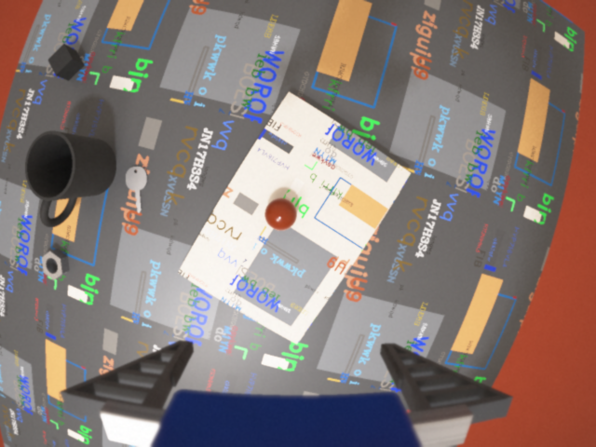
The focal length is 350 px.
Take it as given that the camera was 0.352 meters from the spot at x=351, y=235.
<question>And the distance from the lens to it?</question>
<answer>0.352 meters</answer>
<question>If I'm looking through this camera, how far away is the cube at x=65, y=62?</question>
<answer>0.307 meters</answer>
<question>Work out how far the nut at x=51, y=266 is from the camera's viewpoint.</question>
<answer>0.359 meters</answer>
